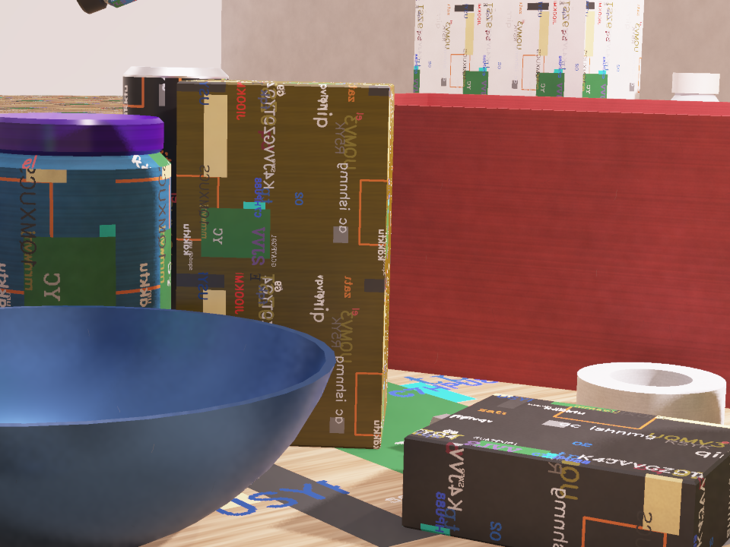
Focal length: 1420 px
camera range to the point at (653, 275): 592 millimetres.
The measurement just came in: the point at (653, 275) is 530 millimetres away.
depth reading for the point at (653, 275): 530 millimetres.
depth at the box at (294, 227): 448 millimetres.
